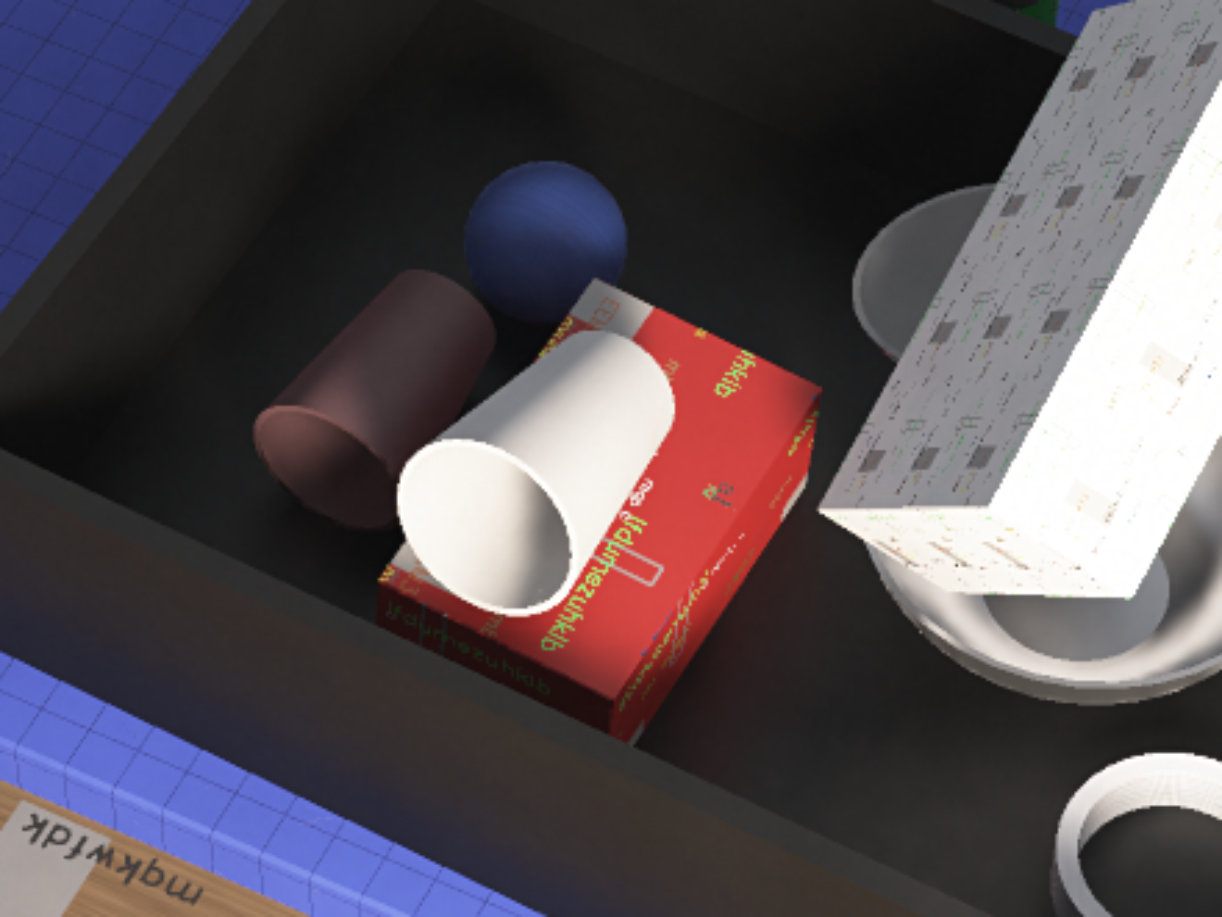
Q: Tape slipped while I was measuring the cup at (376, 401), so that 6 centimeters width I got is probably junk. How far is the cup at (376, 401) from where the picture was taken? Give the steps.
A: True size ~ 5.6 cm
Edge pixels: (330, 344), (428, 442)
Size in the image = sqrt((428 - 330)**2 + (442 - 344)**2) = 139 px
Focal length ~ 5220 px
Distance = focal length * true size / size in the image = 5220 * 5.6 / 139 = 210.3 cm
